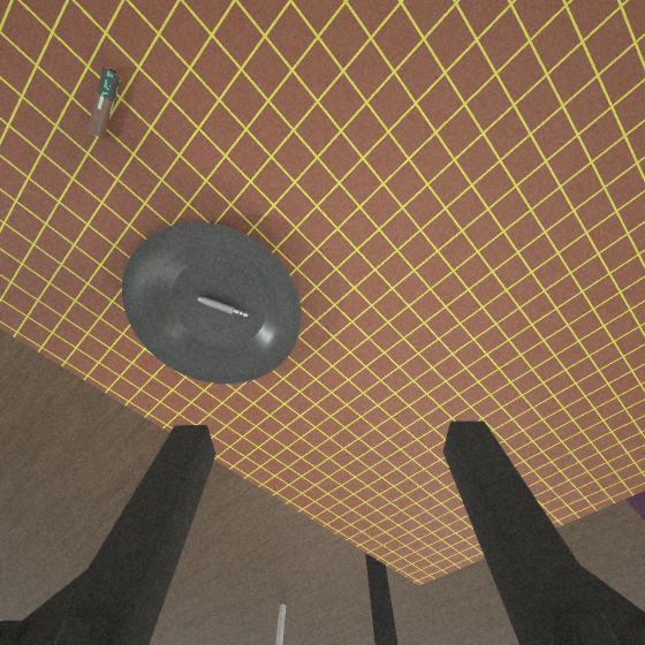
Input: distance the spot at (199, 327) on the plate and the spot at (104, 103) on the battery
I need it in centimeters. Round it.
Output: 18 cm
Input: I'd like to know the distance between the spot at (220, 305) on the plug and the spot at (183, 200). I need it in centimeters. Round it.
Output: 9 cm
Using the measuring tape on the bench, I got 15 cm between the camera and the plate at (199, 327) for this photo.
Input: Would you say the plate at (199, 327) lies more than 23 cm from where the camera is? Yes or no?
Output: no
